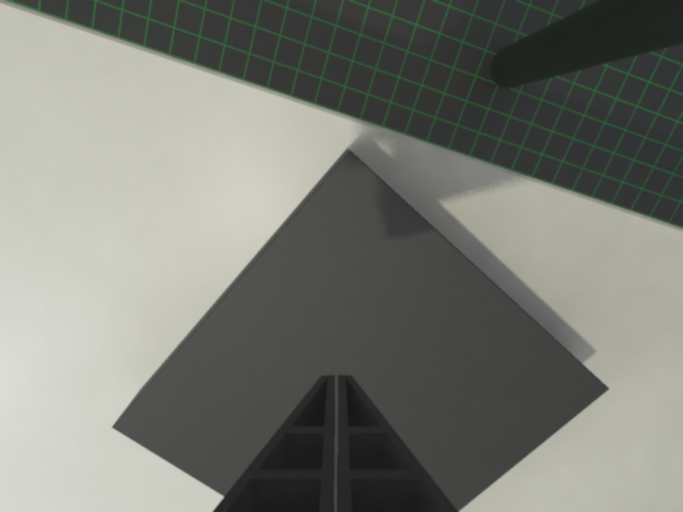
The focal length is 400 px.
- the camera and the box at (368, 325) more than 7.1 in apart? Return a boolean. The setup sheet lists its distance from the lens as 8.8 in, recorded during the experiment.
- true
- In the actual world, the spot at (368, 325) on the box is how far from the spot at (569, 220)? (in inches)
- 5.6 in
